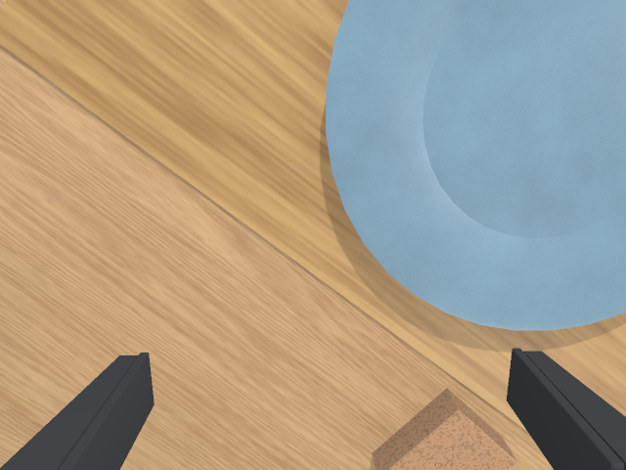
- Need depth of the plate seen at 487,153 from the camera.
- 23.5 cm
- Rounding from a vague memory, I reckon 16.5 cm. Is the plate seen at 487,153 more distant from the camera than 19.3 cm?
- Yep
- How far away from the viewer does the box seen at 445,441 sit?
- 26.2 cm
